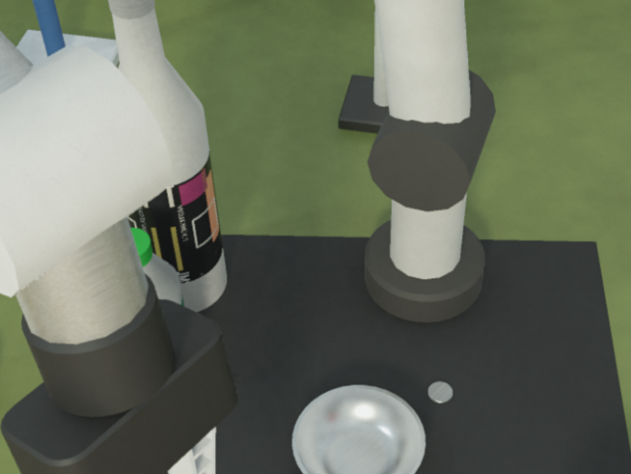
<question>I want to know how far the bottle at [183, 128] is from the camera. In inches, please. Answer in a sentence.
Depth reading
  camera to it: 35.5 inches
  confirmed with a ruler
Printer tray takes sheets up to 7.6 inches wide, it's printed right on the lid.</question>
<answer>It's 35.5 inches.</answer>
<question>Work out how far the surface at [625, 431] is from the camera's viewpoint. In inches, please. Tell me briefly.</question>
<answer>Depth: 37.2 inches.</answer>
